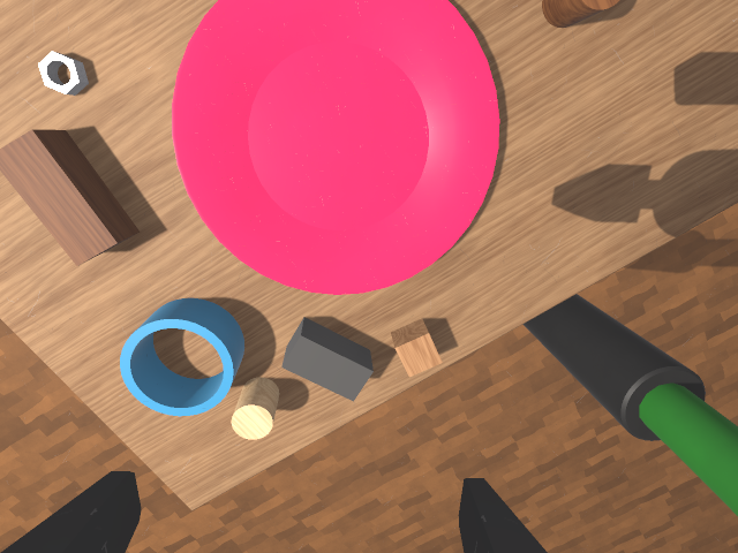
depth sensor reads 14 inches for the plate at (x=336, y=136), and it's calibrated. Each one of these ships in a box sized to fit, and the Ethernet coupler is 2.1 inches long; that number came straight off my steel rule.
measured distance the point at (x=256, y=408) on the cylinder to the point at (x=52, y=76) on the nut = 11.9 inches
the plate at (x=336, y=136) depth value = 14 inches
